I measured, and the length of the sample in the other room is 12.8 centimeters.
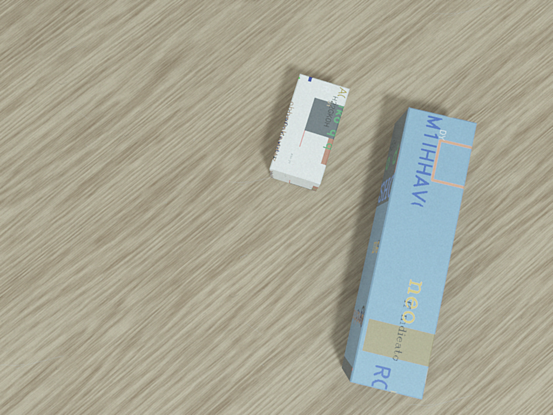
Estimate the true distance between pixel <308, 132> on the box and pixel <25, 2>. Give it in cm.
Around 23.4 centimeters.
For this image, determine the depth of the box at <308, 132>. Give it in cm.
It's about 30.7 centimeters away.
